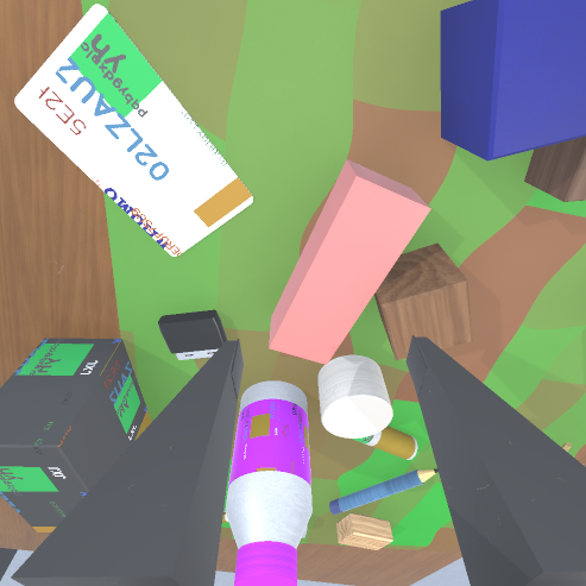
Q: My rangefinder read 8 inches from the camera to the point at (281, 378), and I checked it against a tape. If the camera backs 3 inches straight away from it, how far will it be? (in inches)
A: Going by the figure you gave, it's 11 inches.
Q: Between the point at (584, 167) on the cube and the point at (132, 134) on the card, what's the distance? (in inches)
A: Straight line: 6.2 inches.
